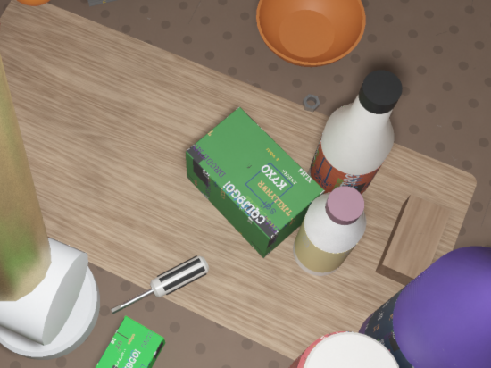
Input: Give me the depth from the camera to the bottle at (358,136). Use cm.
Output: 64.2
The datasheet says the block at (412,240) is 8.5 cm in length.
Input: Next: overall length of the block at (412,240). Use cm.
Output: 8.5
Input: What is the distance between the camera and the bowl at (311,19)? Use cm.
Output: 87.5
